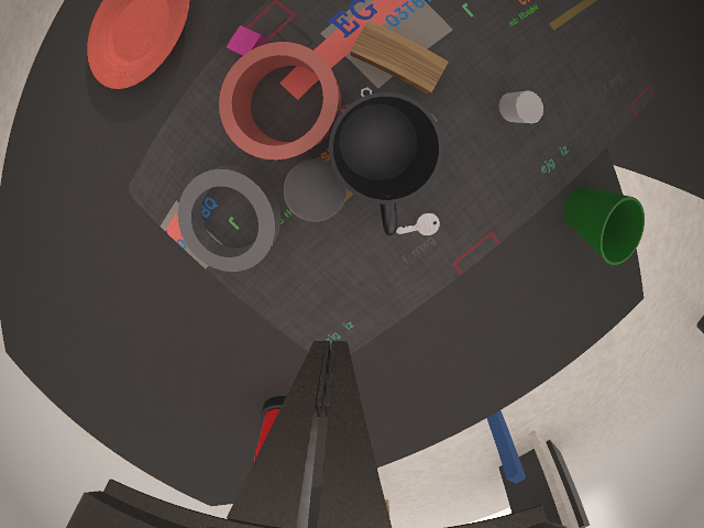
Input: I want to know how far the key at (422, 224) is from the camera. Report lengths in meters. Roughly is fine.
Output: Roughly 0.3 m.
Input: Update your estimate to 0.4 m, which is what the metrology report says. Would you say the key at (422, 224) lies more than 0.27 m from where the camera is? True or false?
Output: True
